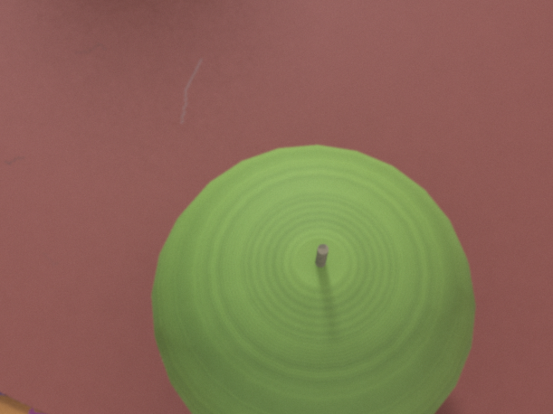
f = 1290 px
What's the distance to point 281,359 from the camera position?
296 millimetres.
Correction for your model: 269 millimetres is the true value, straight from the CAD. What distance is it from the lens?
269 millimetres.
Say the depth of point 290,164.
287 millimetres.
